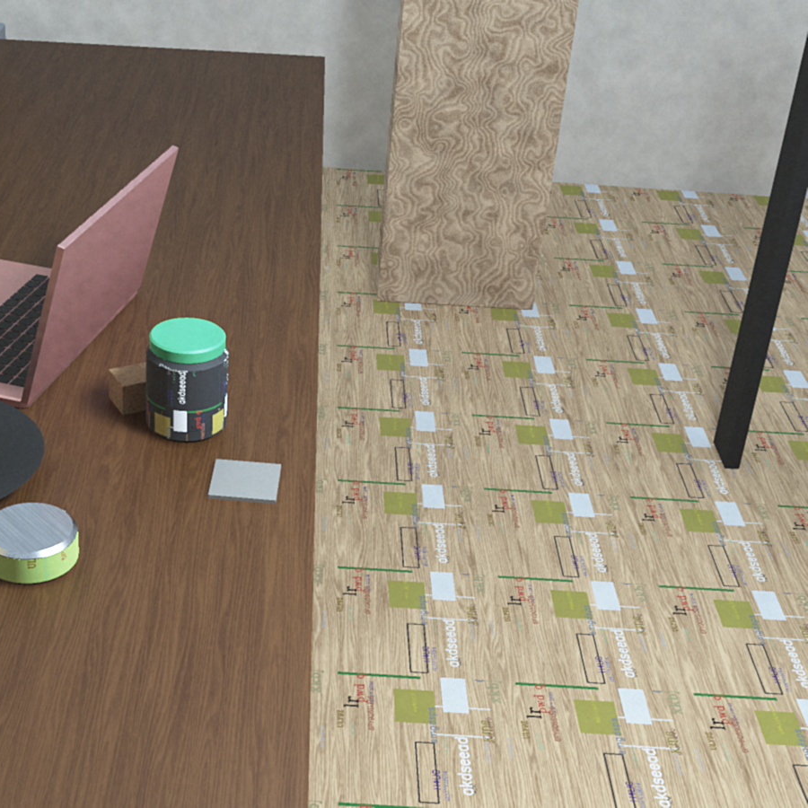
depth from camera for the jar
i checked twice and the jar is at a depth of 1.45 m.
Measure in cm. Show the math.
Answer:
Depth ≈ 145.0 cm (from the question)
Answer: 145.0 cm
